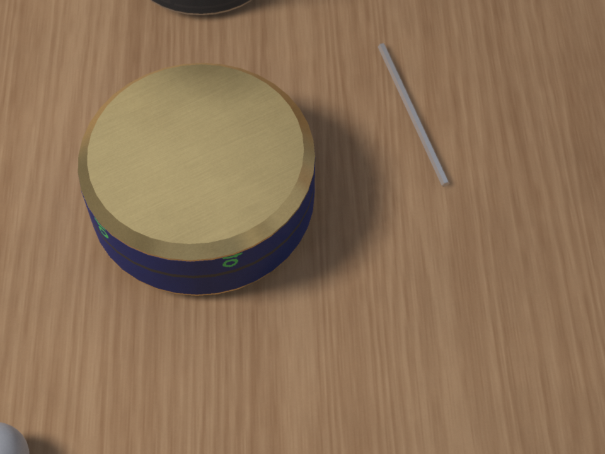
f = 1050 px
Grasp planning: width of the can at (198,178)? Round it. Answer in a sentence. In reality, the can at (198,178) is 8 cm wide.
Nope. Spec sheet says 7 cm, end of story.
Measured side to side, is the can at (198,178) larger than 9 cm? No.
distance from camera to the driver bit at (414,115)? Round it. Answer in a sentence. The distance from the camera to the driver bit at (414,115) is 35 cm.
